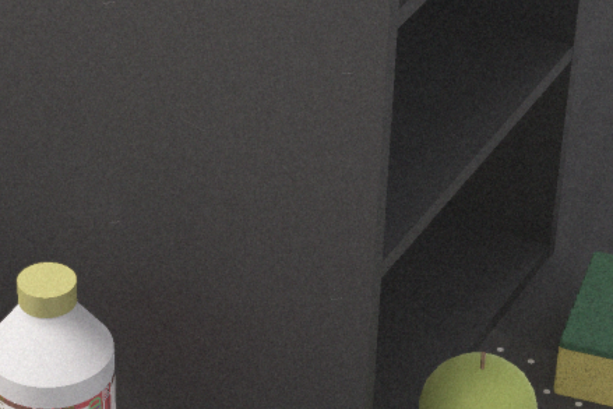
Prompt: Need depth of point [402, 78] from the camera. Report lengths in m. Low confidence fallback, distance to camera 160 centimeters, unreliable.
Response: 1.212

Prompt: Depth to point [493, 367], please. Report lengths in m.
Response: 1.15

